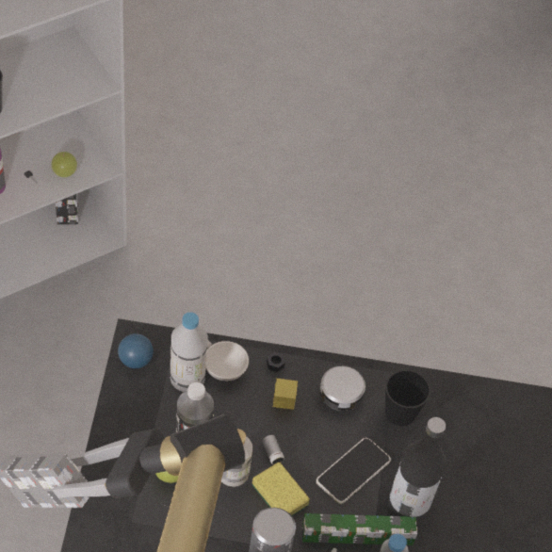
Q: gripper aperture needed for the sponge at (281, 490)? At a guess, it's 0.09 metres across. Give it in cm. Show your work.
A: Depth ≈ 249.3 cm
Edges: (266, 503), (294, 480)
Apparent span = √((294 − 266)² + (503 − 480)²) = 36 px
Focal length ≈ 1370 px
Real span = depth × apparent span ÷ focal length = 249.3 × 36 ÷ 1370 = 6.6 cm
